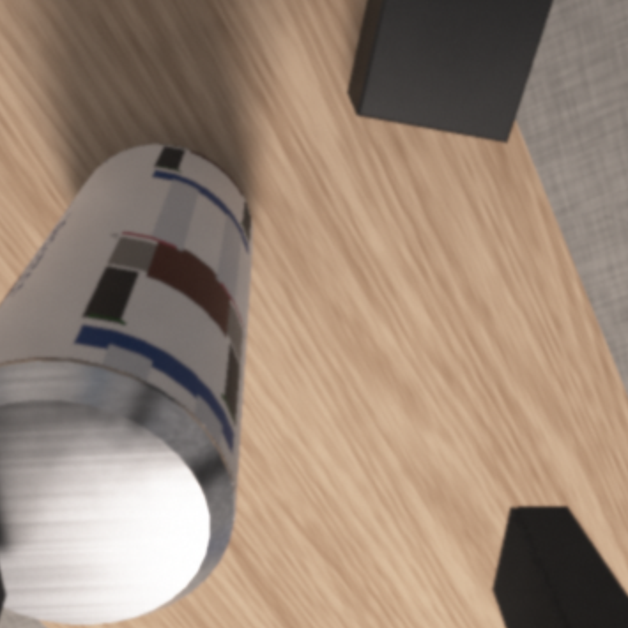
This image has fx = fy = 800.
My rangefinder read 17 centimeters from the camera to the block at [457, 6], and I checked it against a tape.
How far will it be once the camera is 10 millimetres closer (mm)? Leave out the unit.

160

